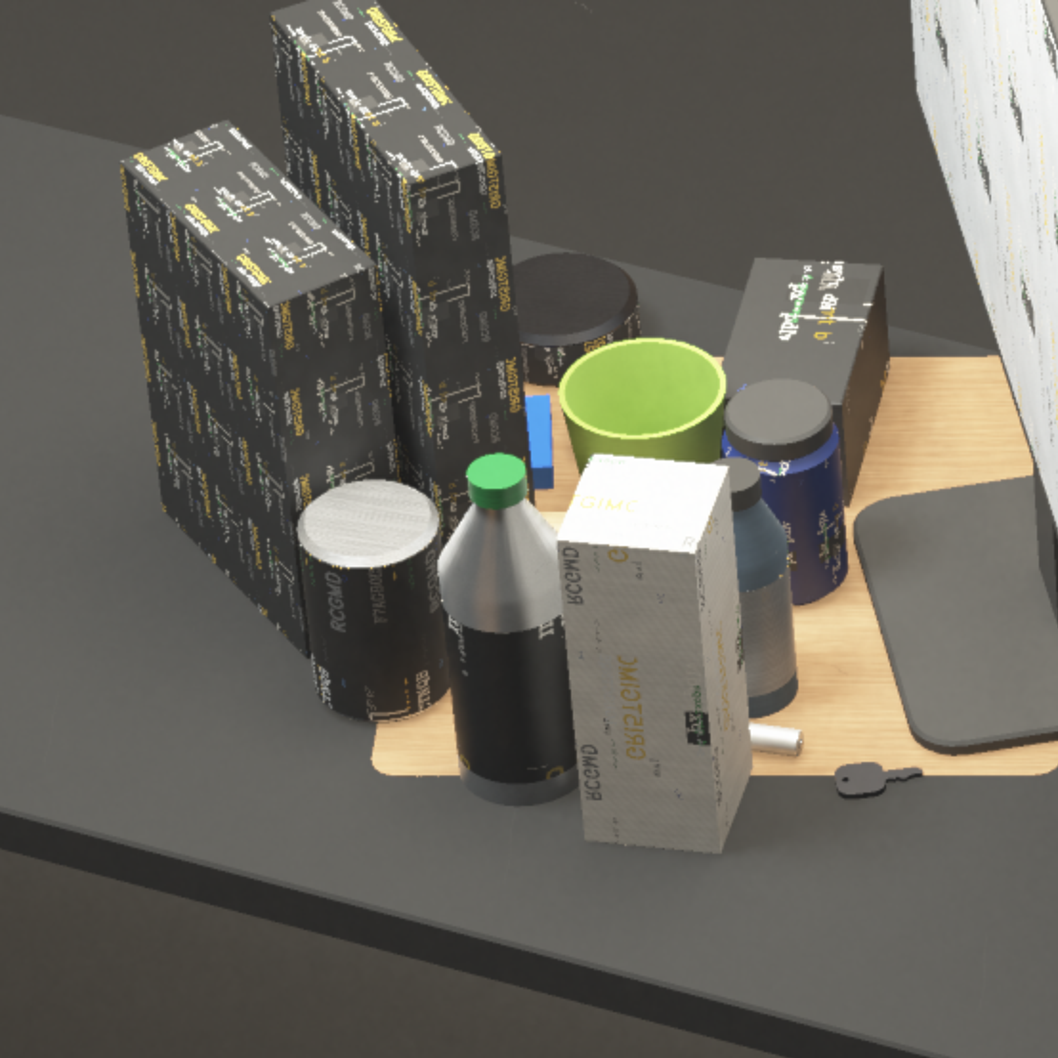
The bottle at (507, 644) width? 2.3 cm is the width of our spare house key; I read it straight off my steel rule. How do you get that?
Distance from the camera ~ 552.8 cm
Endpoints: (445, 635), (563, 625)
Size in pixels = sqrt((563 - 445)**2 + (635 - 625)**2) = 118 px
Focal length ~ 10760 px
Actual size = distance from the camera * size in pixels / focal length = 552.8 * 118 / 10760 = 6.1 cm
